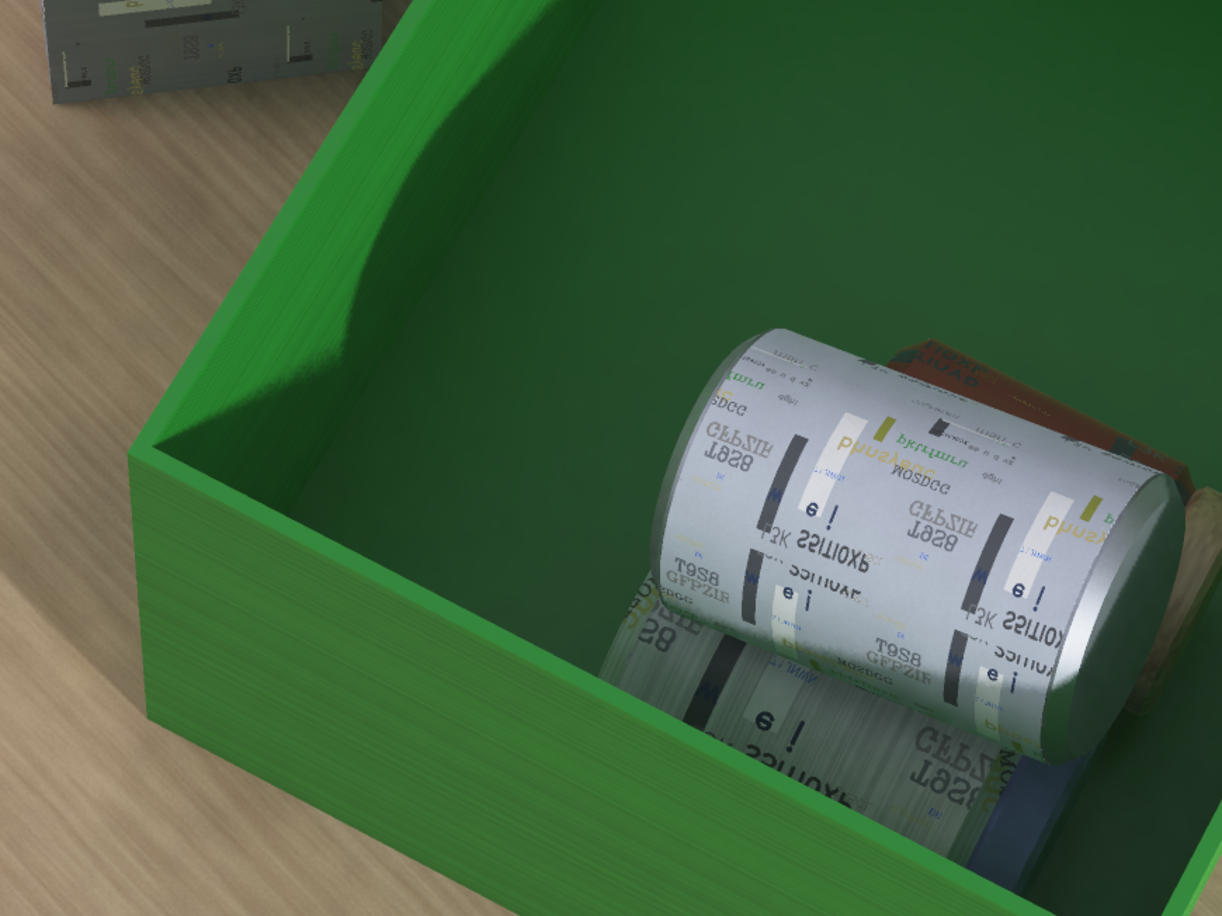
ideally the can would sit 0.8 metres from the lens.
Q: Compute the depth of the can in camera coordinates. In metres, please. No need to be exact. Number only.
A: 1.2
